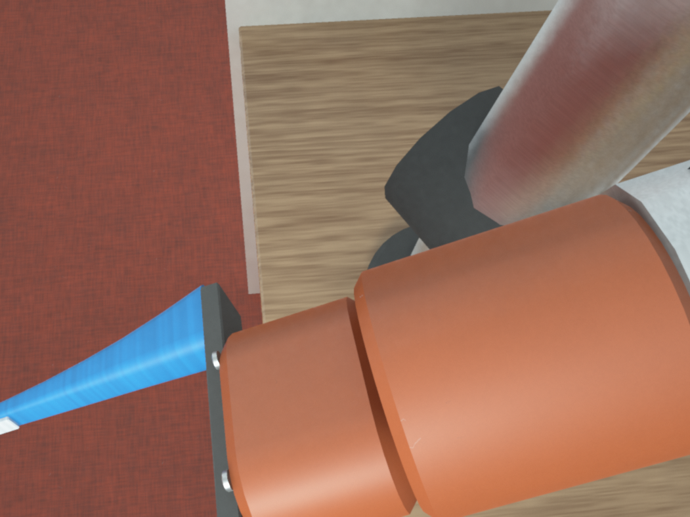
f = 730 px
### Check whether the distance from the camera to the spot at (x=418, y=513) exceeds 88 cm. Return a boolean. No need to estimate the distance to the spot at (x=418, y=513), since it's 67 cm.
false

